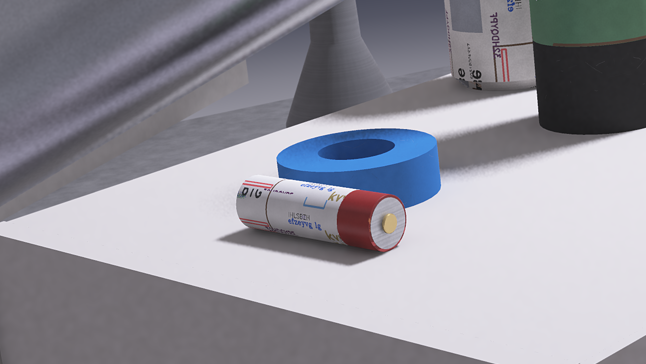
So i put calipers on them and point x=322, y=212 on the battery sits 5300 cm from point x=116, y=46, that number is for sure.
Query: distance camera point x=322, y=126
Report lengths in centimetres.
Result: 75.6 cm.
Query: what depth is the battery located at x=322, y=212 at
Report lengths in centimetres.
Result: 56.2 cm.
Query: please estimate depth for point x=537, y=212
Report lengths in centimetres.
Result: 58.1 cm.
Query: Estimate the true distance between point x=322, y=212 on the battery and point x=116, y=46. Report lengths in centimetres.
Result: It looks closer to 26.8 cm, so I'd double-check that 5300 cm.
